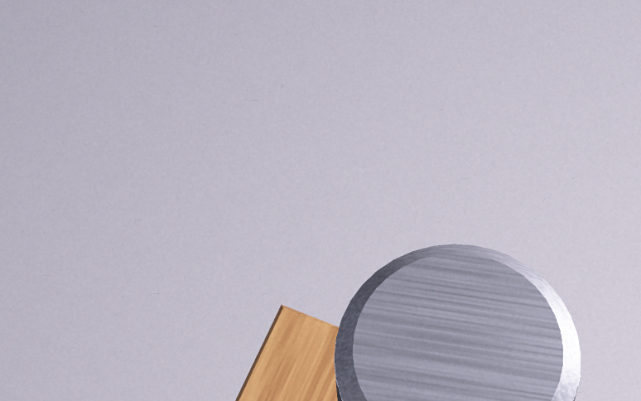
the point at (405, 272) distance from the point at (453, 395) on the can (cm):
3
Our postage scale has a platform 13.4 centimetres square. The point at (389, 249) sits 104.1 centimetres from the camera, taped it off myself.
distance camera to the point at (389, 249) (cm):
104.1
